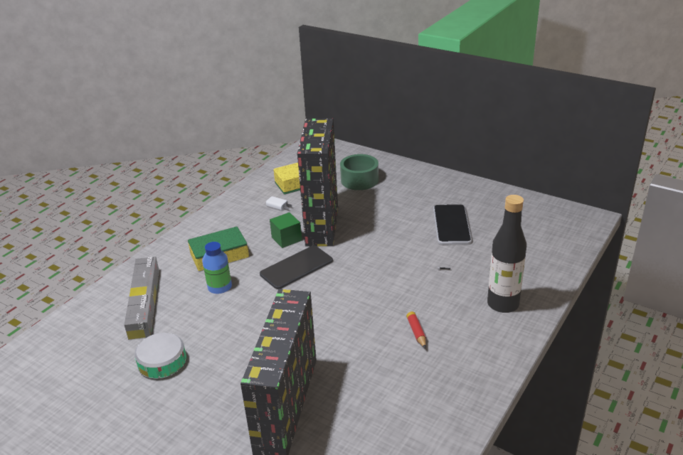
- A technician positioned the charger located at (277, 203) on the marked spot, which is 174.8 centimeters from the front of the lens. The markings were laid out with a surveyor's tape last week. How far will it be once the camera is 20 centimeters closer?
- 154.8 centimeters
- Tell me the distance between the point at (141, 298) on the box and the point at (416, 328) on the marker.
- Approx. 54.4 centimeters
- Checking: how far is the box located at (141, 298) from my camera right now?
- Approx. 143.3 centimeters
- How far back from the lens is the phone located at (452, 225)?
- Approx. 165.5 centimeters
